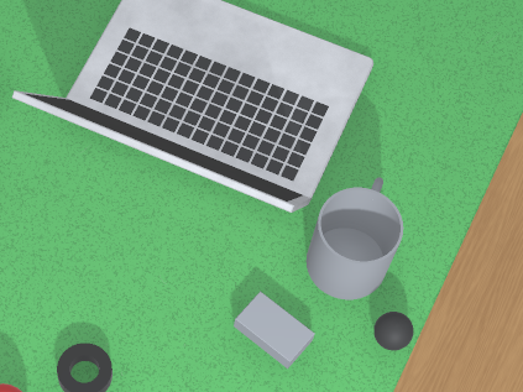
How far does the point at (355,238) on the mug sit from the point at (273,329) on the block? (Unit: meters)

0.16

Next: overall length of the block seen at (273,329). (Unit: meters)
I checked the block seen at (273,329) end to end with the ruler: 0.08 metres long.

0.08

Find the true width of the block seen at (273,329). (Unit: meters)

0.05

